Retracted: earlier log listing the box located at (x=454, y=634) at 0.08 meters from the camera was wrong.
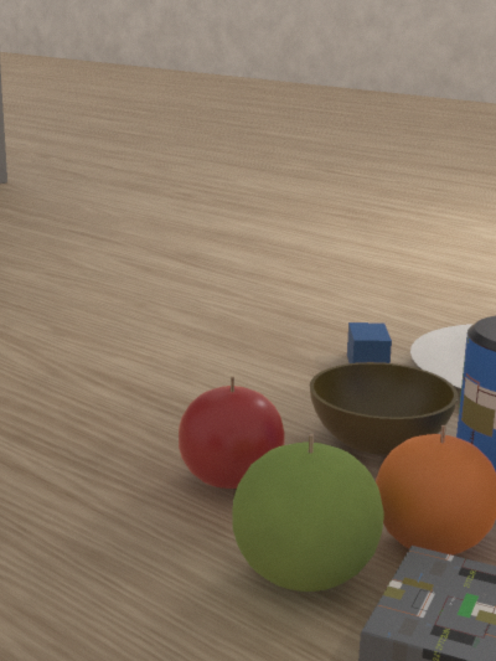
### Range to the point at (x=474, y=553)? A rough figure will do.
0.56 meters

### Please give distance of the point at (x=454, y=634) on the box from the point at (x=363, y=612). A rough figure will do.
0.07 meters

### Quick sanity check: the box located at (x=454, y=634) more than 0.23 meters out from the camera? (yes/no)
yes

